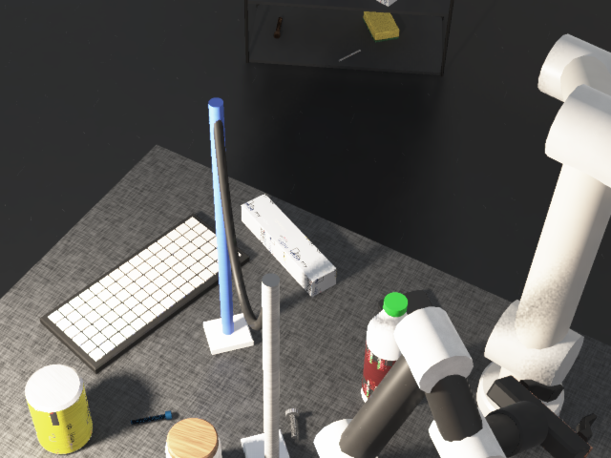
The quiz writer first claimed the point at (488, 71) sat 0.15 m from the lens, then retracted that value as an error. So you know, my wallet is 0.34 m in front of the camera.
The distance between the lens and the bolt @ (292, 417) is 1.52 m.
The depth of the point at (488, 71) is 2.99 m.
